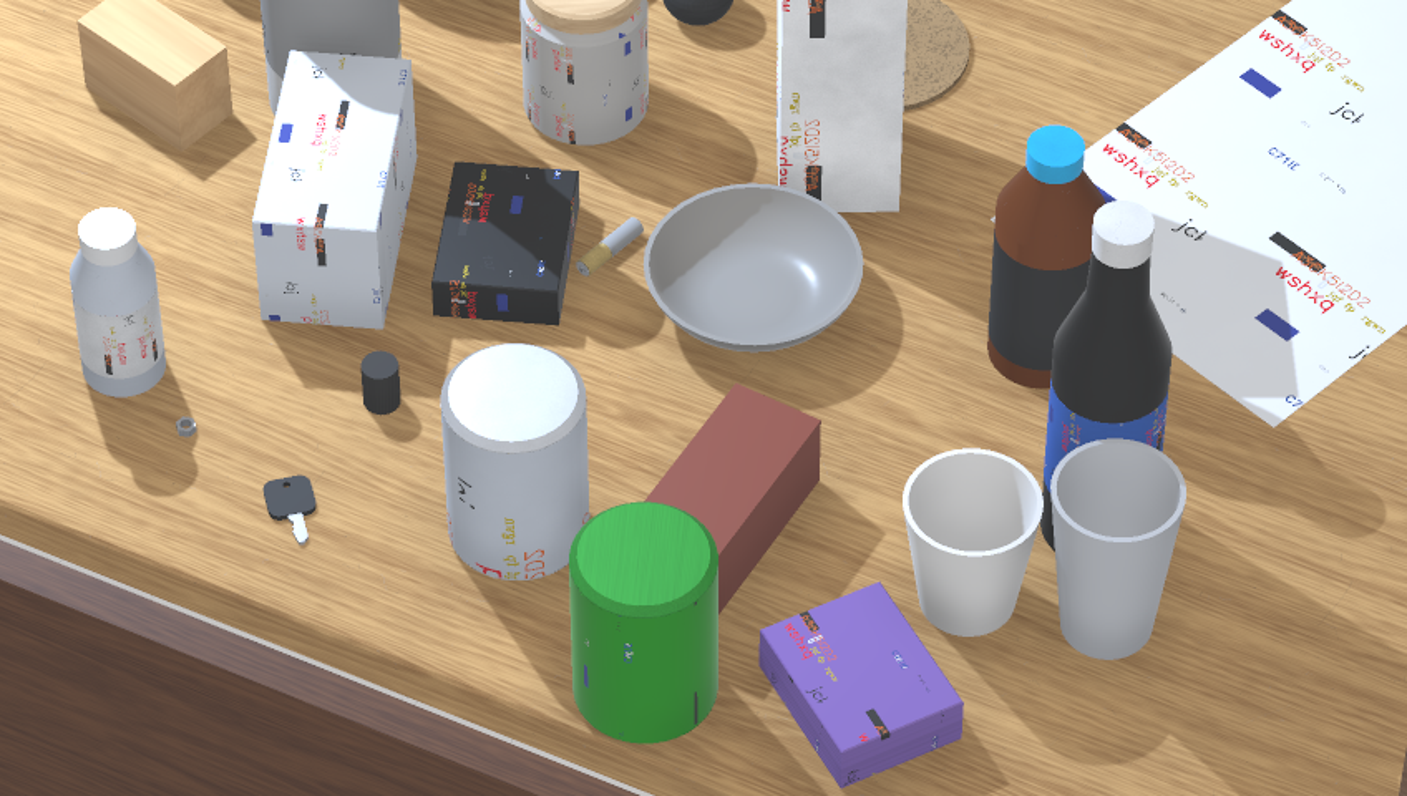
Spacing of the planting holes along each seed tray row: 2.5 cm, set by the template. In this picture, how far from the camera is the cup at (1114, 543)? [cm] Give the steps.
True span ≈ 11.7 cm
Edges: (1118, 440), (1118, 657)
Apparent span = 657 − 440 = 217 px
Focal length ≈ 5250 px
Depth = focal length × true span ÷ apparent span = 5250 × 11.7 ÷ 217 = 283.1 cm
